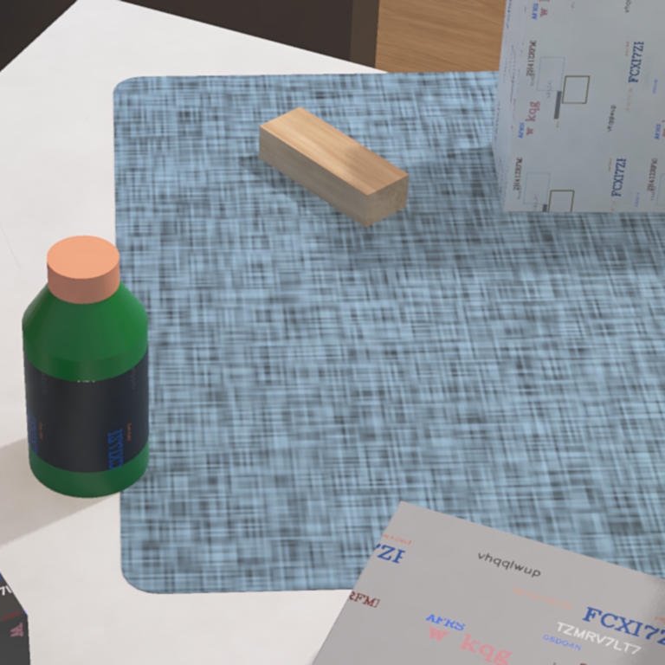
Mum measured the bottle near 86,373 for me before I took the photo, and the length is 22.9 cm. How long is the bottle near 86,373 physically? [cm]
22.9

